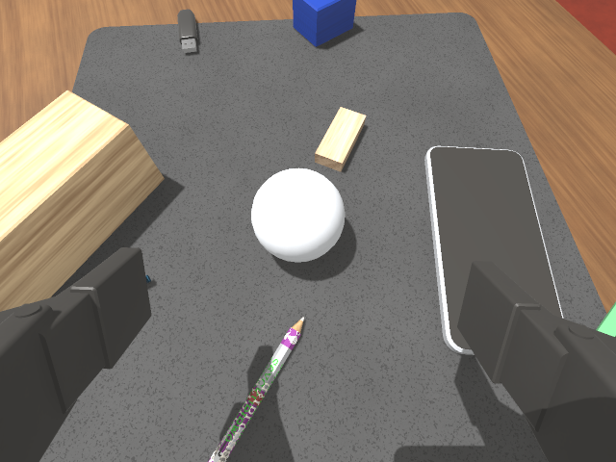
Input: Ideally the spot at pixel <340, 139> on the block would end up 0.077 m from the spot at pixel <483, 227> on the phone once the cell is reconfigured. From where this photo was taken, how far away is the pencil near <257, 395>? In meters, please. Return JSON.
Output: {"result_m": 0.186}
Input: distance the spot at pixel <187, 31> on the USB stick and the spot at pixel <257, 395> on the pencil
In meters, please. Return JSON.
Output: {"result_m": 0.307}
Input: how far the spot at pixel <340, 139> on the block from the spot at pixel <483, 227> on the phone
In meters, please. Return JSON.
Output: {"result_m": 0.118}
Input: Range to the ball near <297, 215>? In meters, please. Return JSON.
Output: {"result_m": 0.18}
